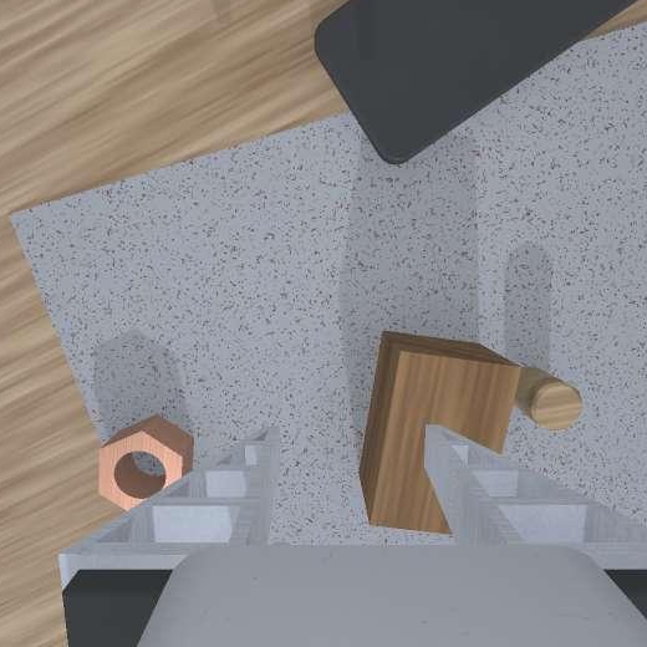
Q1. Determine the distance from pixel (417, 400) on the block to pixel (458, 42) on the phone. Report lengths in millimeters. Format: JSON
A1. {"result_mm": 153}

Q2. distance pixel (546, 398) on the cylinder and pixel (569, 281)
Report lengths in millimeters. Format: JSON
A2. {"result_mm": 62}

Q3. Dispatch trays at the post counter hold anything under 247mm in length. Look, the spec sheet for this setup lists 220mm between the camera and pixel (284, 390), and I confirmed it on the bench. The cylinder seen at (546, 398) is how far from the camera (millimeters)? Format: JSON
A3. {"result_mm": 194}

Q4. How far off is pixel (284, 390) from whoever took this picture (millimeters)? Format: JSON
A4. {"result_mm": 220}

